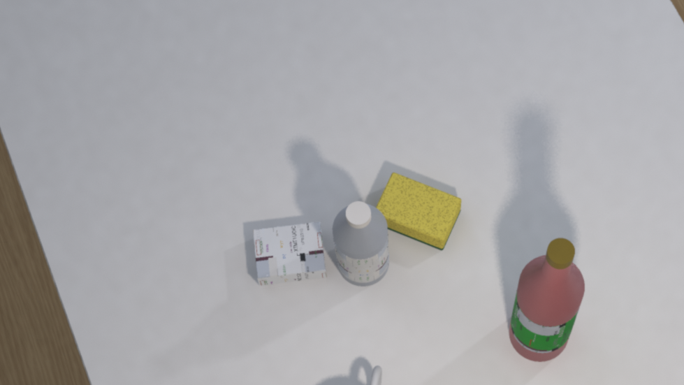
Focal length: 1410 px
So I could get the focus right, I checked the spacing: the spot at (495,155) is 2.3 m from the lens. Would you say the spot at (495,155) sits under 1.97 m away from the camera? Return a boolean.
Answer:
false
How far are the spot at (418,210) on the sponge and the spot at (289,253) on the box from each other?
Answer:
0.21 m
